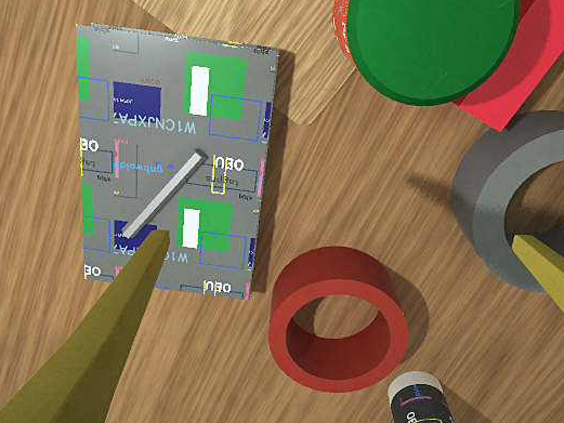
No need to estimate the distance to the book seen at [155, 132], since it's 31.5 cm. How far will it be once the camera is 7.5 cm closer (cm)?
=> 24 cm
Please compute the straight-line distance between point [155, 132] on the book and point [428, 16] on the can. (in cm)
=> 18.7 cm
